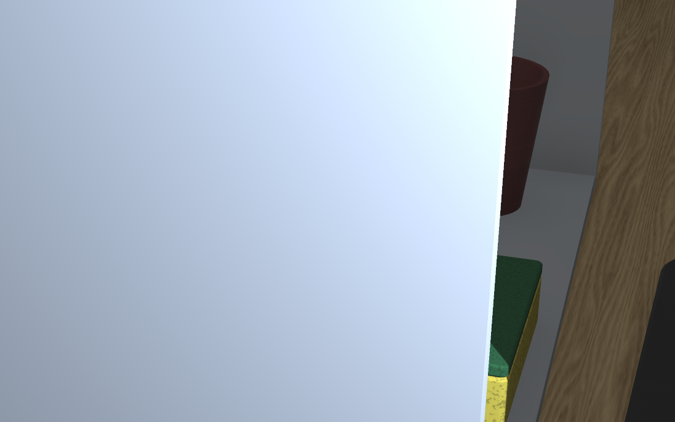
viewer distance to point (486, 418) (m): 0.646
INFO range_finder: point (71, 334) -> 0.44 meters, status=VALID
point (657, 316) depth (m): 0.752
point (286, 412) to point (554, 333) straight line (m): 0.326
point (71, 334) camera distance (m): 0.44
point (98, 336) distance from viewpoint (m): 0.438
